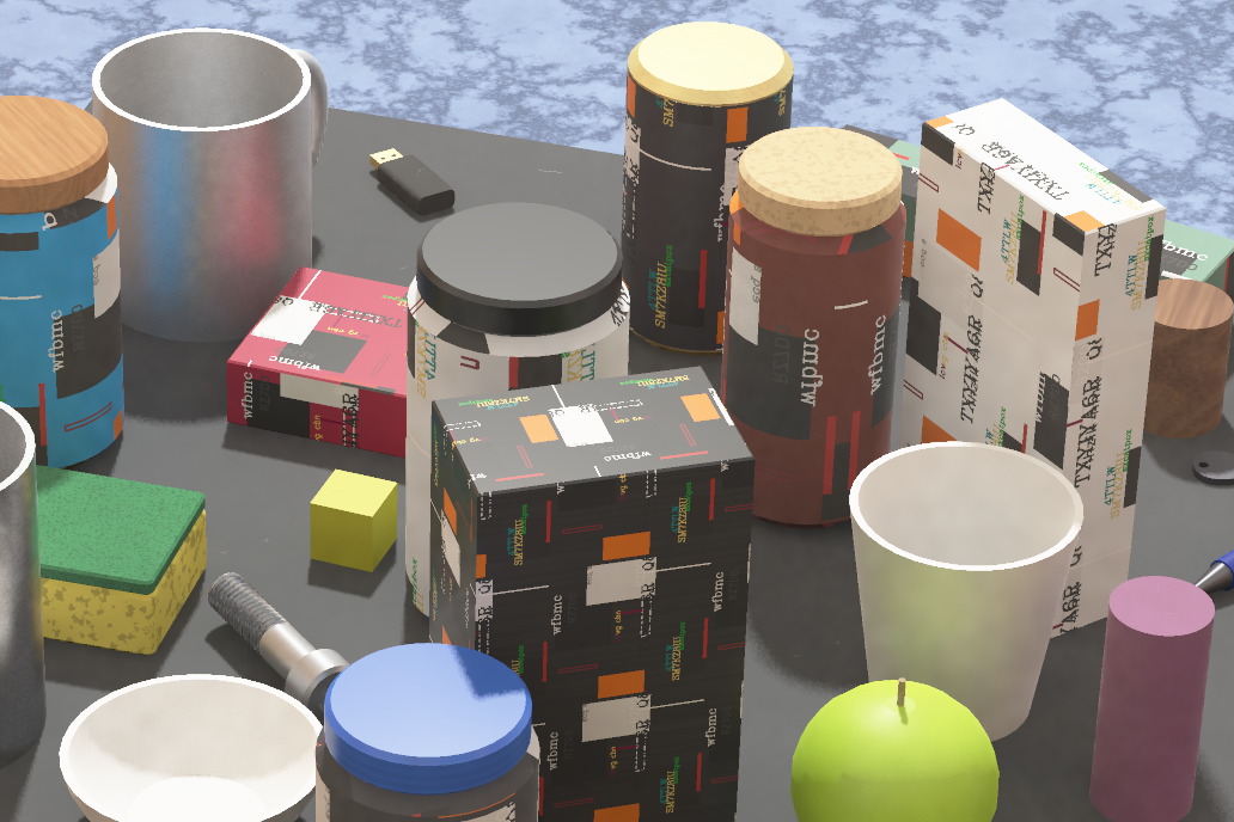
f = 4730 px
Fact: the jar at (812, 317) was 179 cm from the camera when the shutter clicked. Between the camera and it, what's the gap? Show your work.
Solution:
Distance from the camera ≈ 179.0 cm (as stated)
There's nothing to calculate: the depth is 179.0 cm.
